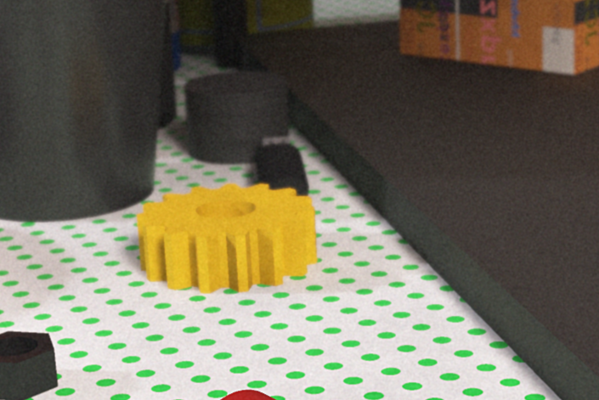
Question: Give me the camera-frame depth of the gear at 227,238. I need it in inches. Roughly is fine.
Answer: roughly 14 in

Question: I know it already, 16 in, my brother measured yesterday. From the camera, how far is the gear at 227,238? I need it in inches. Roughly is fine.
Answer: 16 in

